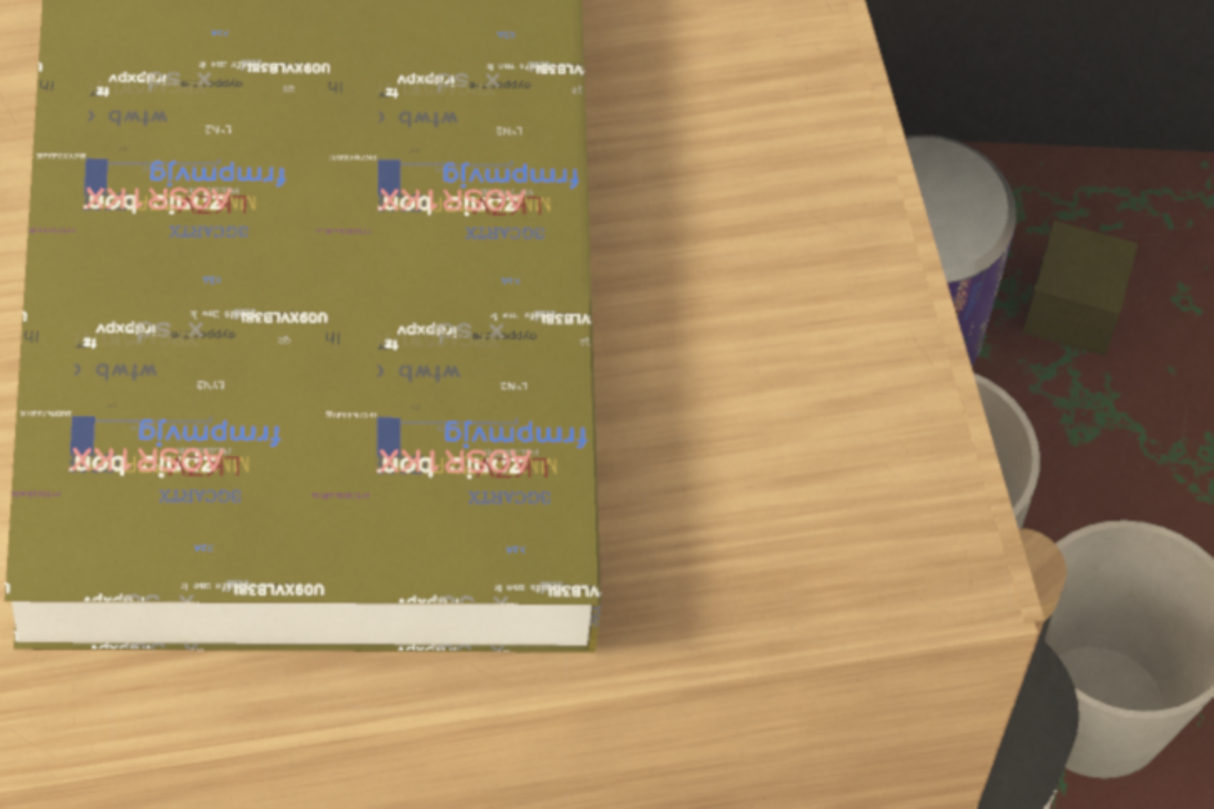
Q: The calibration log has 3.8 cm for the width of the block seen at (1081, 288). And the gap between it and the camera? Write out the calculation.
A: Actual size = 3.8 cm (given)
Edge pixels: (1039, 277), (1123, 300)
Size in pixels = √((1123 − 1039)² + (300 − 277)²) = 87 px
Focal length ≈ 3710 px
Distance from the camera = focal length × actual size ÷ size in pixels = 3710 × 3.8 ÷ 87 = 162.0 cm
